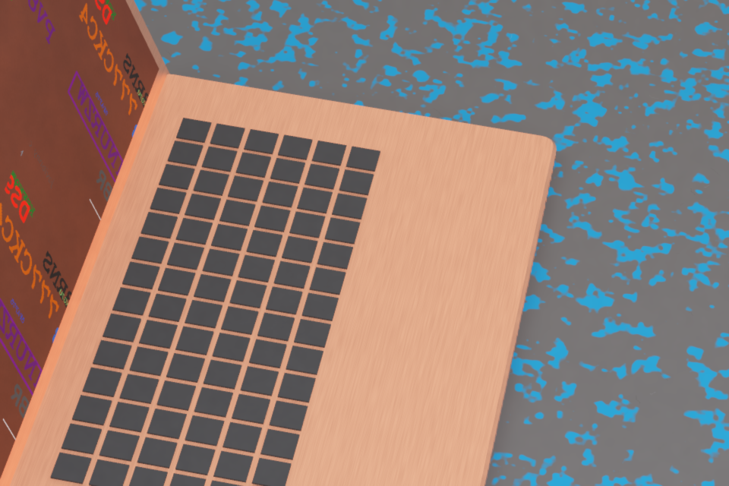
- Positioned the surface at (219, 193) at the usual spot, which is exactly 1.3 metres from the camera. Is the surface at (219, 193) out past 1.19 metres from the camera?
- yes
